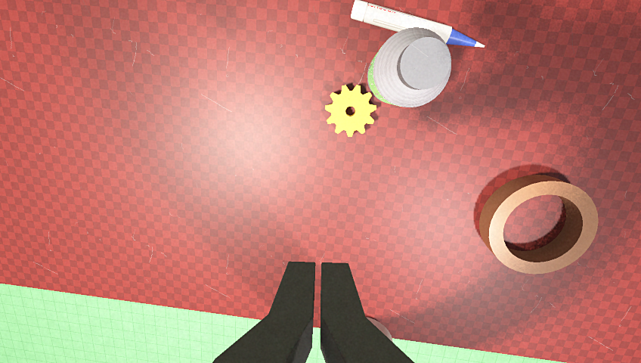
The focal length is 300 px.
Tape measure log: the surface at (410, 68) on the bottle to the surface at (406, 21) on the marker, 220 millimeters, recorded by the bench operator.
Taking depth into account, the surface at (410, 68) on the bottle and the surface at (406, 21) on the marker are 220 millimeters apart.
